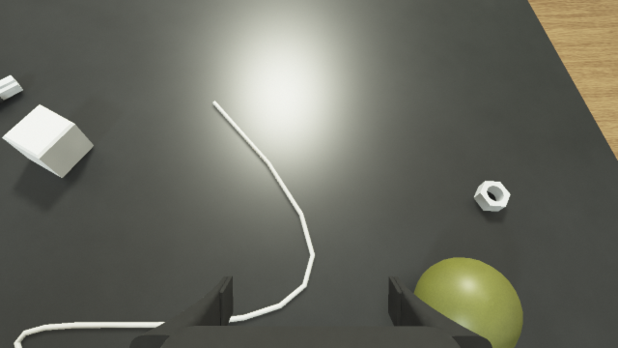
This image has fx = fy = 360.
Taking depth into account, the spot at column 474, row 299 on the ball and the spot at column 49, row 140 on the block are 27 cm apart.
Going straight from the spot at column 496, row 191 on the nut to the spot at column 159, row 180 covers 24 cm.
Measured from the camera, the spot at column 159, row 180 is 26 cm away.
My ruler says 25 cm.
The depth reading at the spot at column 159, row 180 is 25 cm.
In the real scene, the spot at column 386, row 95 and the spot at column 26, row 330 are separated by 29 cm, point to point.
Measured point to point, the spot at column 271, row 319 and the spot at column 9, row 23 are 32 cm apart.
